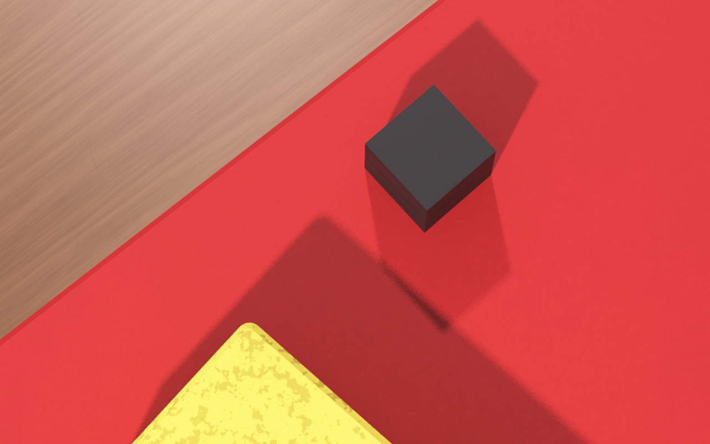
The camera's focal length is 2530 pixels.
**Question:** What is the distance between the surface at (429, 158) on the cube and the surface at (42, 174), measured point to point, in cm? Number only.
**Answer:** 82.6

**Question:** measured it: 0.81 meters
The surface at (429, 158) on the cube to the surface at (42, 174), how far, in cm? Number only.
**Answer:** 81

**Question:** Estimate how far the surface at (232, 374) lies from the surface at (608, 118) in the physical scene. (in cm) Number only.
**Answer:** 13.6

